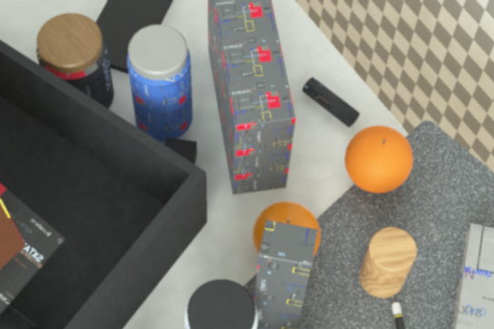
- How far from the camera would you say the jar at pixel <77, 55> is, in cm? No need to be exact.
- Relative to the camera, the jar at pixel <77, 55> sits at a depth of 107 centimeters.
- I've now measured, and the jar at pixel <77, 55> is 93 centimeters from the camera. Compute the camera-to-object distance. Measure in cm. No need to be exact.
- The camera depth at the jar at pixel <77, 55> is 93 centimeters.
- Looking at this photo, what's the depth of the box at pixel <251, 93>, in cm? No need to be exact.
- The camera depth at the box at pixel <251, 93> is 88 centimeters.
